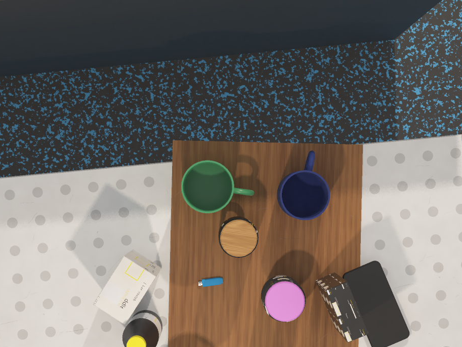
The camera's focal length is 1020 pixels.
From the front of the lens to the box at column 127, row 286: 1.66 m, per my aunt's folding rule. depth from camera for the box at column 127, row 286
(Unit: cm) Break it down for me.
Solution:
Depth ≈ 166.0 cm (your figure)
Answer: 166.0 cm
